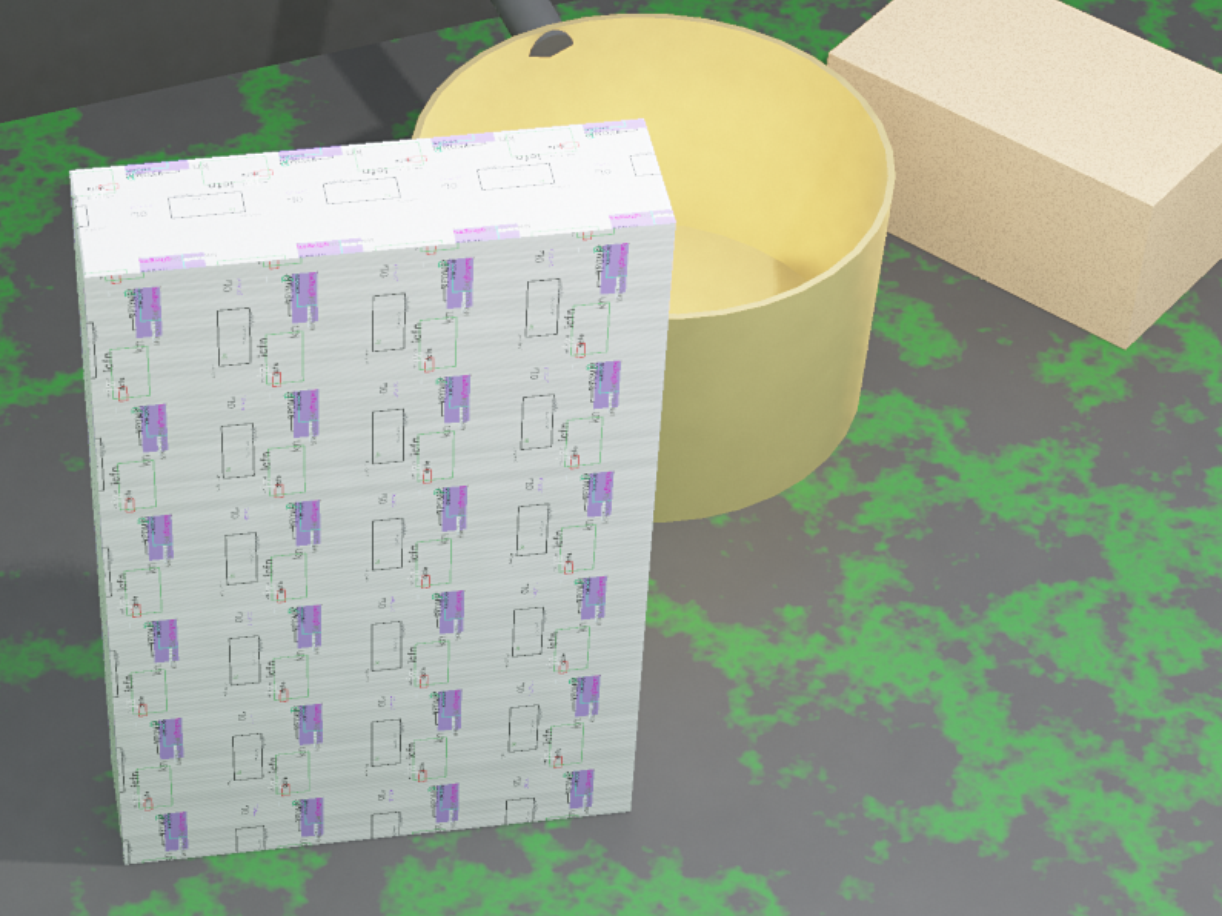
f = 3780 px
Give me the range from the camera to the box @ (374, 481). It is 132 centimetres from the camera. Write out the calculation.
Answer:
Distance from the camera = 132.0 cm (your figure)
Answer: 132.0 cm
